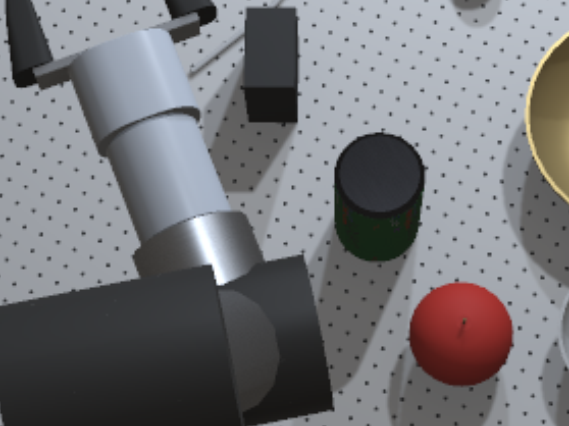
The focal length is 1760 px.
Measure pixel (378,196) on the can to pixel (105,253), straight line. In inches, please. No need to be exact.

Straight line: 10 inches.

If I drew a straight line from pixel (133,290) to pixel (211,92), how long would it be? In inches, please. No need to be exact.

Estimated: 26 inches.

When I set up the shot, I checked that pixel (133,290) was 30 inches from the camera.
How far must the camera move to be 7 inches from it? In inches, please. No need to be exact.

Going by the figure you gave, it's 23 inches.

